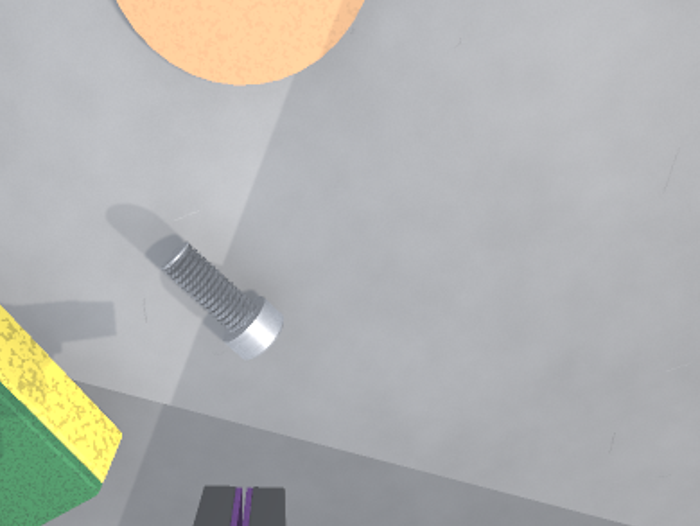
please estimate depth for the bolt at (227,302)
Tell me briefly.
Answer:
It's about 20 centimeters away.
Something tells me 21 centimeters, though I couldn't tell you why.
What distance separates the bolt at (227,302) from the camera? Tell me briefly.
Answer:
Depth: 20 centimeters.
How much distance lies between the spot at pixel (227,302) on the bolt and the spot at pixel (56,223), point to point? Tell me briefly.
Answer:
Looks like 7.9 centimeters.
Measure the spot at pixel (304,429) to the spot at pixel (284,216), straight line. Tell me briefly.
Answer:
Looks like 11.1 centimeters.
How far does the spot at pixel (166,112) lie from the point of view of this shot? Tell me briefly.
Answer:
18.4 centimeters, roughly.
